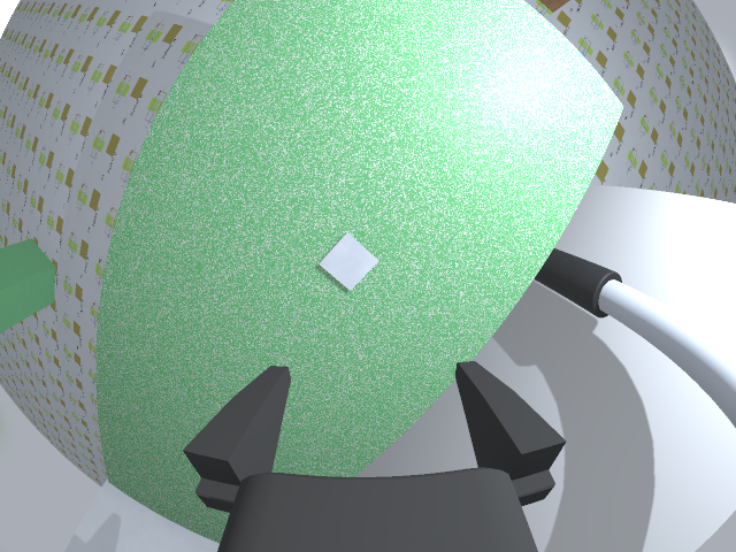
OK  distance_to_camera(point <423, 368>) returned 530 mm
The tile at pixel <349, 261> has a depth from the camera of 455 mm.
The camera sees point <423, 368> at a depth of 530 mm.
